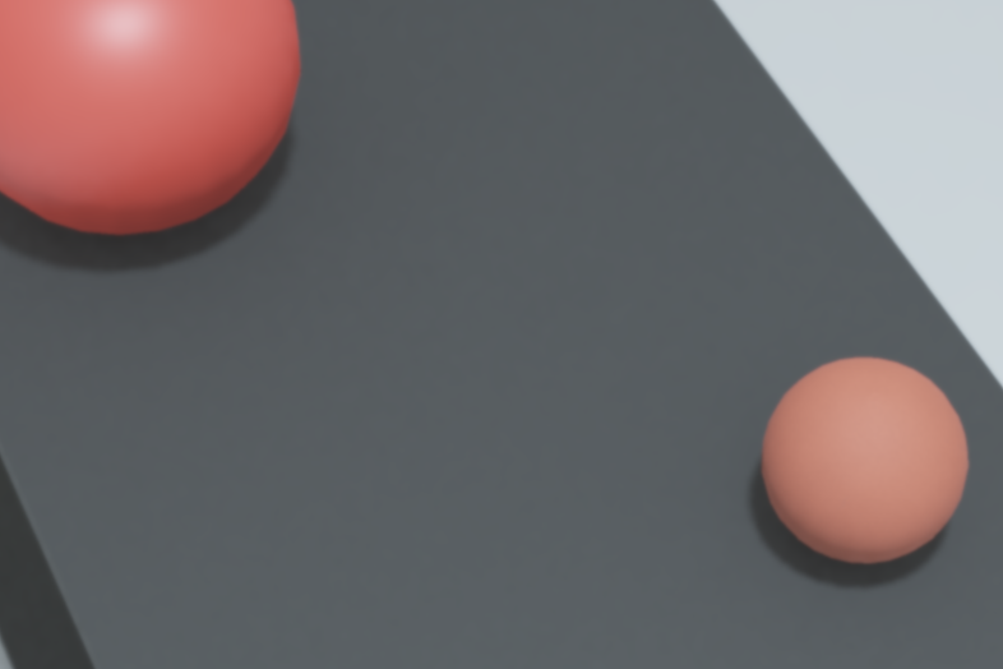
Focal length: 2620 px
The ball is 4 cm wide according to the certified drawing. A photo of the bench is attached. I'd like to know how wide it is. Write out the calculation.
True span = 4.0 cm (from the question)
Answer: 4.0 cm
